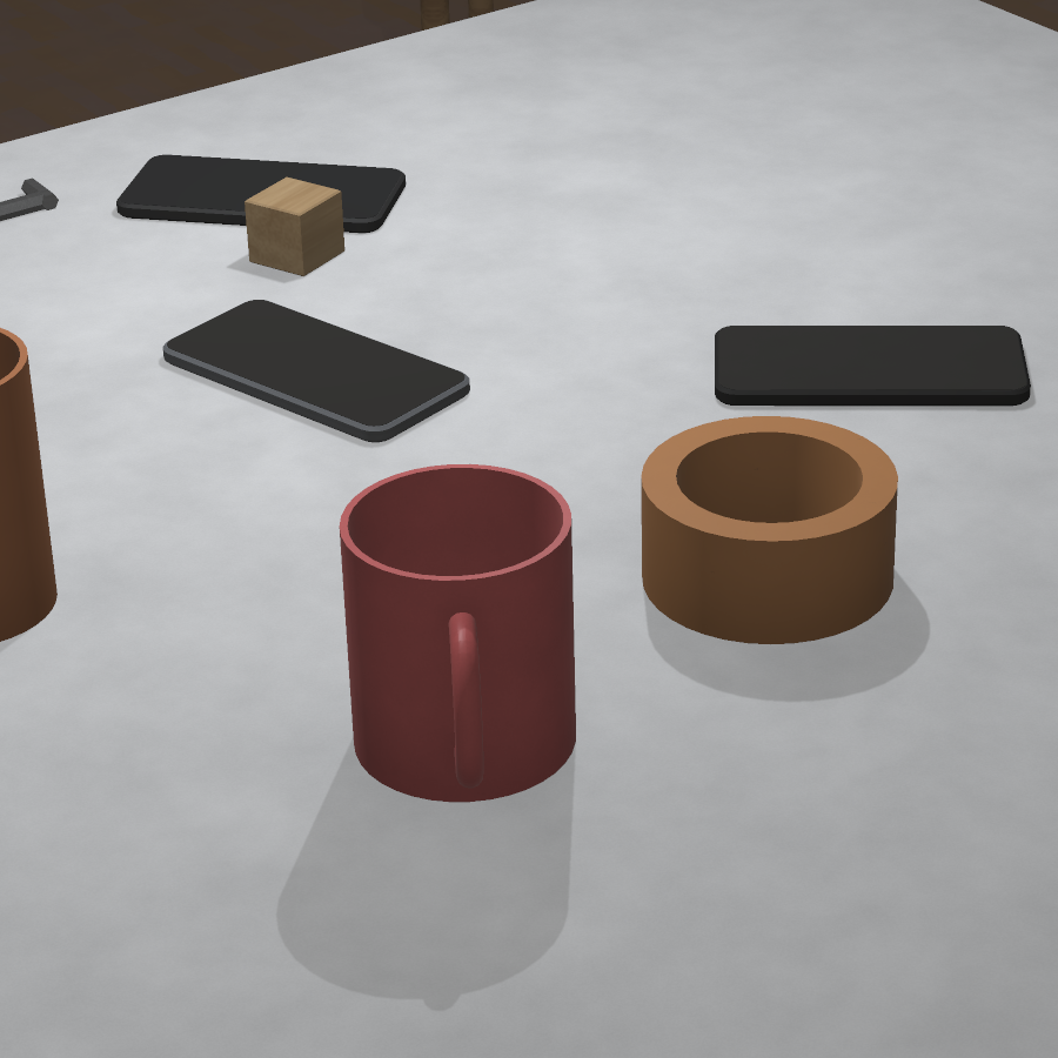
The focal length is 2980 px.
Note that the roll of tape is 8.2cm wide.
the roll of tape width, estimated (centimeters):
8.2
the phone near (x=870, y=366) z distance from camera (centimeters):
111.4
